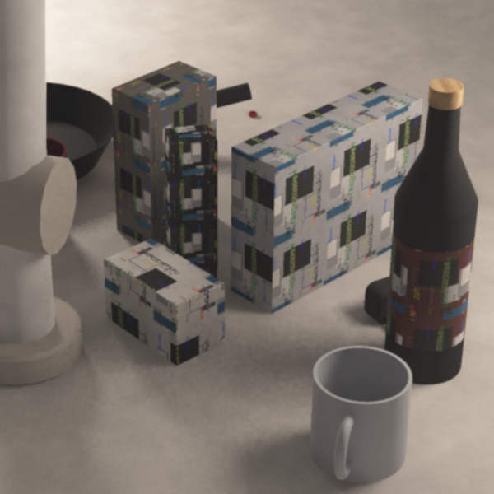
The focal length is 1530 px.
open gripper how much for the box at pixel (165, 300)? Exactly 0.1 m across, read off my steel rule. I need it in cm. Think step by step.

Physical size = 10.0 cm (your figure)
So the width is 10.0 cm.
